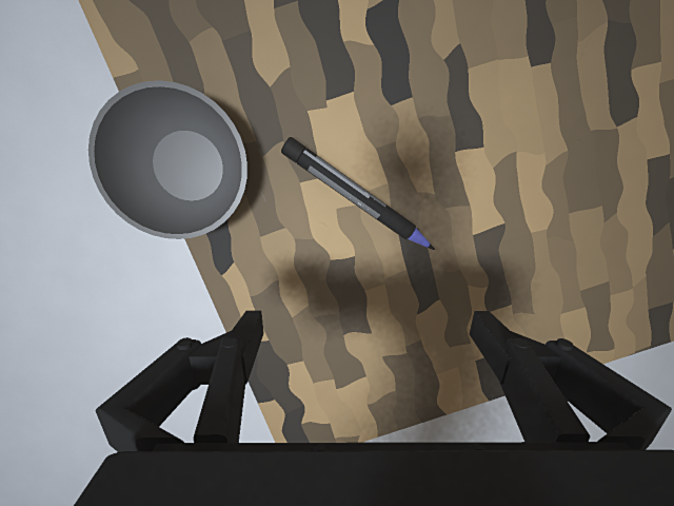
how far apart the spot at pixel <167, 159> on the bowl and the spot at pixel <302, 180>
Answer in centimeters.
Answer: around 8.7 centimeters
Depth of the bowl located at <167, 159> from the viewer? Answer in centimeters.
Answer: around 19.8 centimeters
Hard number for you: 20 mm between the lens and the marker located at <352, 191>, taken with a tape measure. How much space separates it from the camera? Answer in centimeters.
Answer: It looks closer to 20.3 centimeters, so I'd double-check that 20 mm.
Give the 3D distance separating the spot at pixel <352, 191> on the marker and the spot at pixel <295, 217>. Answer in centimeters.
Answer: around 4.5 centimeters
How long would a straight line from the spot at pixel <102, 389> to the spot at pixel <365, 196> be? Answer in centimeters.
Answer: around 24.9 centimeters
